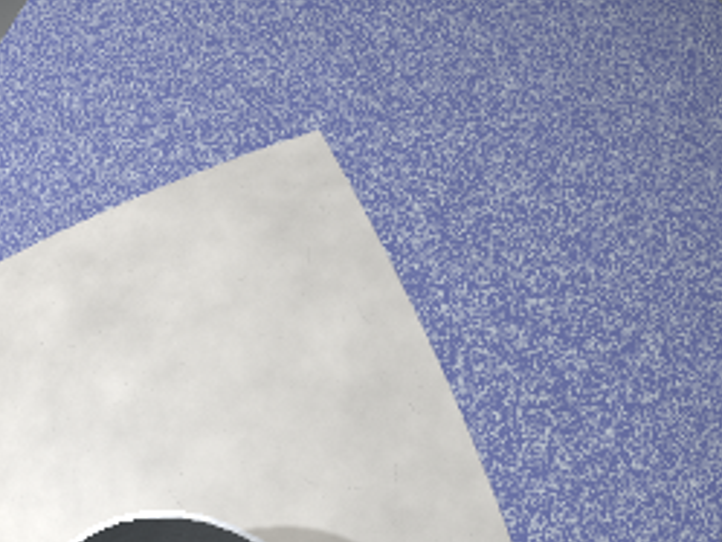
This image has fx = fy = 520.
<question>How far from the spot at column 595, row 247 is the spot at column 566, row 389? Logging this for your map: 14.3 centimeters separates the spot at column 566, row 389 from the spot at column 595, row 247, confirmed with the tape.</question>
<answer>The Euclidean distance from the spot at column 566, row 389 to the spot at column 595, row 247 measures 14.3 centimeters.</answer>
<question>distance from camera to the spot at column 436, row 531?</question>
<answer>The scene depth at the spot at column 436, row 531 is 33.6 centimeters.</answer>
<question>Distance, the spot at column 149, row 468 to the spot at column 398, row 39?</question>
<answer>As the crow flies, the spot at column 149, row 468 to the spot at column 398, row 39 is 54.5 centimeters.</answer>
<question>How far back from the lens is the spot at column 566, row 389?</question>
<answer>Seen from the camera, the spot at column 566, row 389 lies at a depth of 39 centimeters.</answer>
